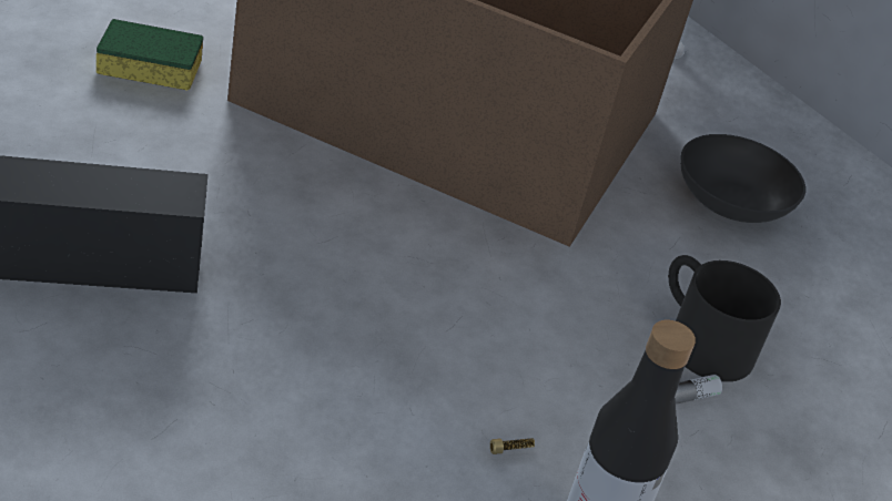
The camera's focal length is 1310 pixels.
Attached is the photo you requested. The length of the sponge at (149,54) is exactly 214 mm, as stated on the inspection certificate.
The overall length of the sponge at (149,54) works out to 214 mm.
